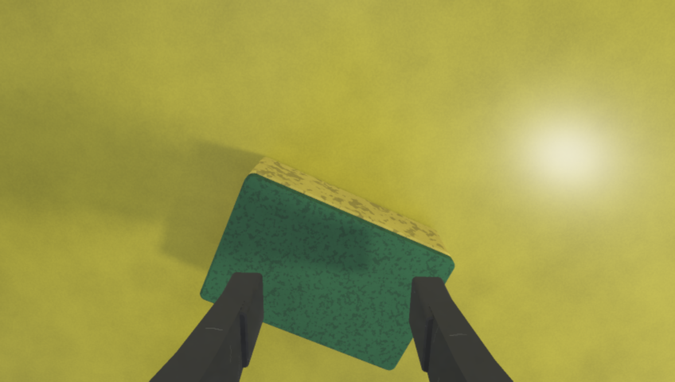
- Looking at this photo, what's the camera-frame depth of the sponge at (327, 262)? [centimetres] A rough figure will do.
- 16 cm
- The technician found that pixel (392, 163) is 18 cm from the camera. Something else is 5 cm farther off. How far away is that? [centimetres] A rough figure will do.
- 23 cm
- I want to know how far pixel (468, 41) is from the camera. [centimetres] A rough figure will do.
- 16 cm
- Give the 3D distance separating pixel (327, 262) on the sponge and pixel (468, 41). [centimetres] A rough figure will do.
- 10 cm
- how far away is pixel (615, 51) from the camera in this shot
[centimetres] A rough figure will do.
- 17 cm
